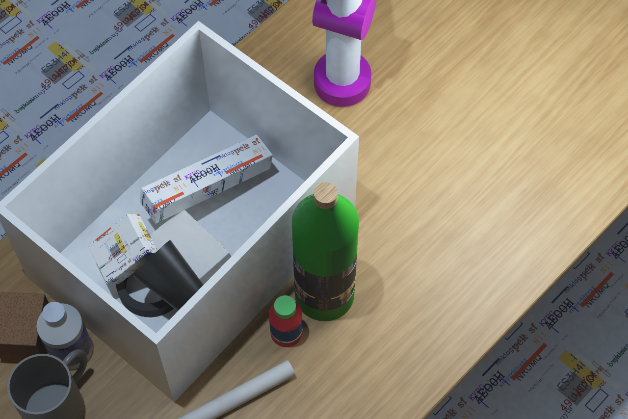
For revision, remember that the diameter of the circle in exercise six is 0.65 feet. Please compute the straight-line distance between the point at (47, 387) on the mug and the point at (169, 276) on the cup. around 0.8 feet
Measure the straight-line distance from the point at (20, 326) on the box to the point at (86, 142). around 0.9 feet
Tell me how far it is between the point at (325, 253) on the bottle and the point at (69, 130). around 4.7 feet
